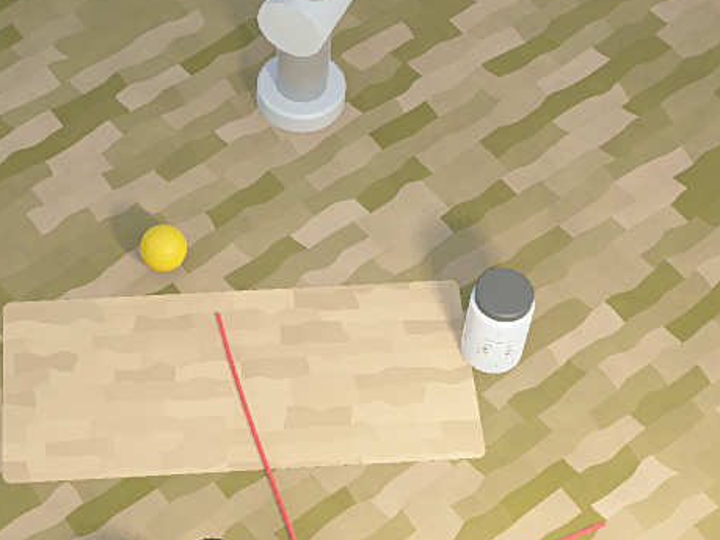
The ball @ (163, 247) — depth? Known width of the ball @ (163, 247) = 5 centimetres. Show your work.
Physical size: about 5.0 cm (your figure)
Edges: (147, 231), (180, 264)
Apparent size = sqrt((180 - 147)^2 + (264 - 231)^2) = 47 px
Focal length: about 1850 px
Distance from the camera = focal length * physical size / apparent size = 1850 * 5.0 / 47 = 196.8 cm
